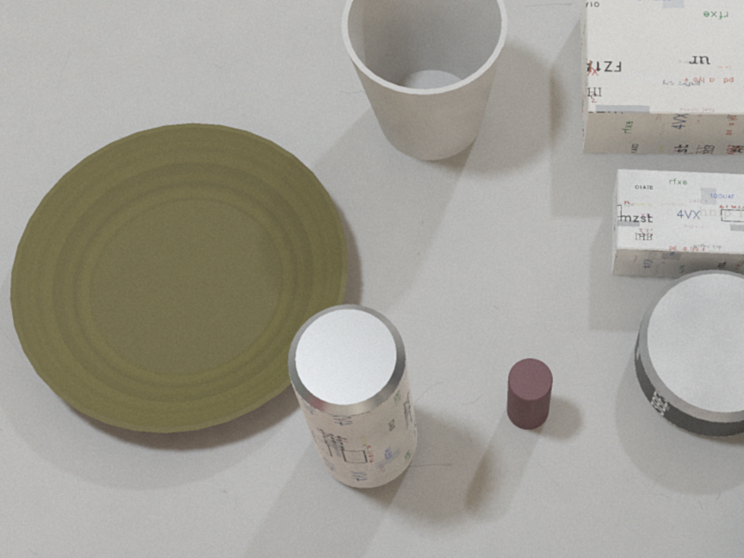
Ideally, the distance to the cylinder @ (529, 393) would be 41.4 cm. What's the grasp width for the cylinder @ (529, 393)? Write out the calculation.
Depth ~ 73.6 cm
Edge pixels: (507, 393), (550, 394)
Size in pixels = sqrt((550 - 507)**2 + (394 - 393)**2) = 43 px
Focal length ~ 1460 px
Actual size = depth * size in pixels / focal length = 73.6 * 43 / 1460 = 2.2 cm
